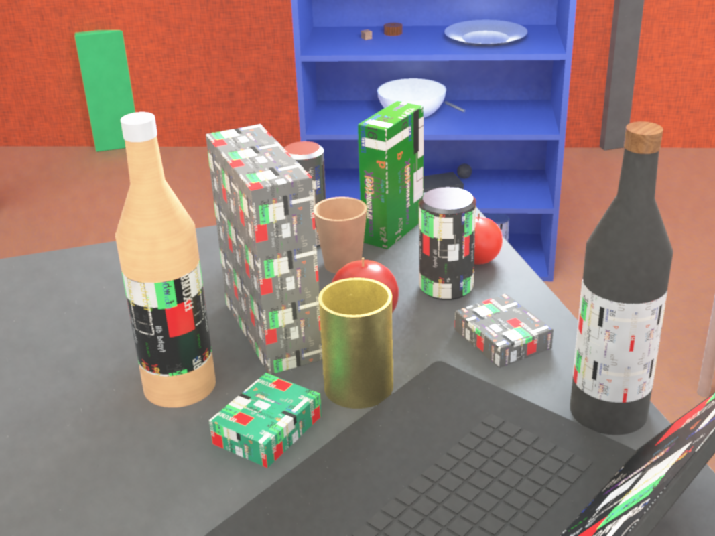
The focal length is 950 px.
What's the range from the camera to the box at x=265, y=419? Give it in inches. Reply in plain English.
I'd estimate 35.6 in.

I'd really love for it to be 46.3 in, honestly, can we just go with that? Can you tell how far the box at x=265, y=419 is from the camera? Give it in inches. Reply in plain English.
About 35.6 in.

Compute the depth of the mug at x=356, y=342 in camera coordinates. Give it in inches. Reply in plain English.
That's 36.3 in.

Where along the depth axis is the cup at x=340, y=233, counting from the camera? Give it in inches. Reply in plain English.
45.6 in or so.

